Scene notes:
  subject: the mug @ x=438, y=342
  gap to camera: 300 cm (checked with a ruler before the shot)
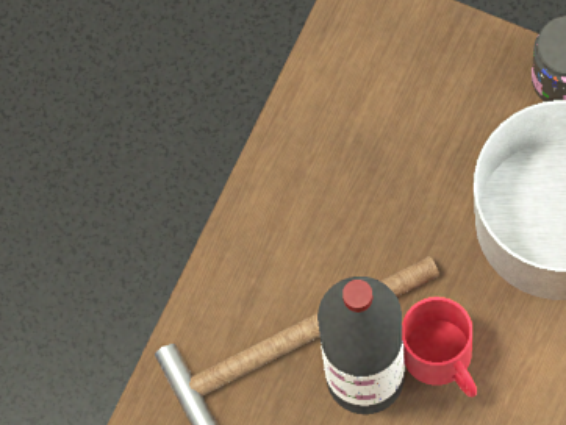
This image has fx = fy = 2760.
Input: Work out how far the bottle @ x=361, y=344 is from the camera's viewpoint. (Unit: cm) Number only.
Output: 276
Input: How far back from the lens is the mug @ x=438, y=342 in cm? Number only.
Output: 300
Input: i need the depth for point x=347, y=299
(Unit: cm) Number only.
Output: 271
